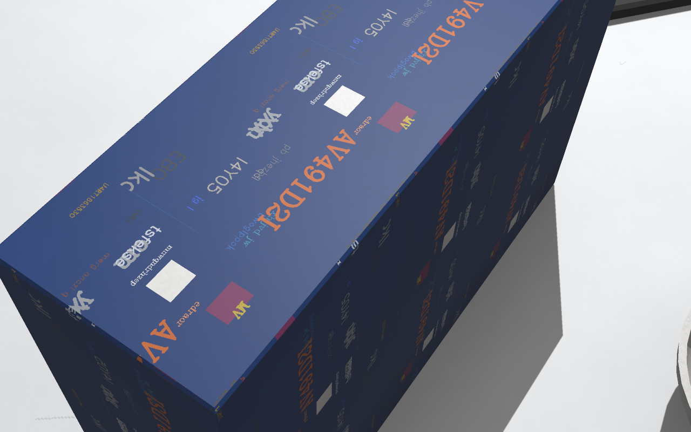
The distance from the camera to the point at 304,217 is 21 centimeters.
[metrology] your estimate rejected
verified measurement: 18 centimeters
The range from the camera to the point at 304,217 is 18 centimeters.
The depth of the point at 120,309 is 16.7 centimeters.
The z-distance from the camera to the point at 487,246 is 29.8 centimeters.
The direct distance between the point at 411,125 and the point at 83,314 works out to 8 centimeters.
